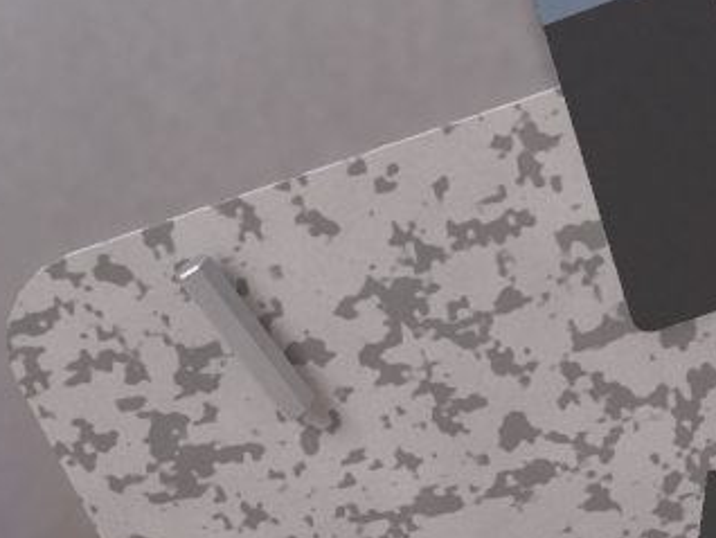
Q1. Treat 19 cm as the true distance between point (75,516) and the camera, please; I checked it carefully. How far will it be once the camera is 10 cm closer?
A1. 9 cm

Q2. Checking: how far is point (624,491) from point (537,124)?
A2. 7.1 cm

